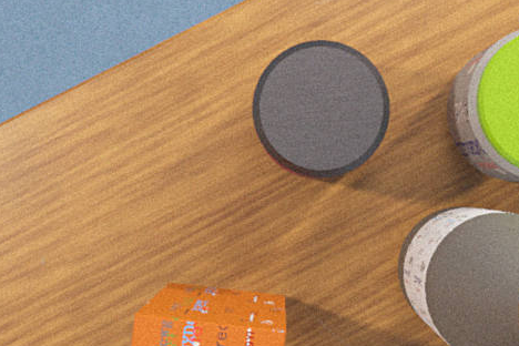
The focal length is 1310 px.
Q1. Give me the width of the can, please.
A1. Approximately 7.3 cm.

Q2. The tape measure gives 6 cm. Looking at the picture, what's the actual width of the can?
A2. No need to estimate: it's 6 cm.

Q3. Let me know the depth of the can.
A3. The camera is 57.1 cm from the can.

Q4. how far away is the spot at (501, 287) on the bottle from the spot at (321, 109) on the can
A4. I get 13.8 cm.

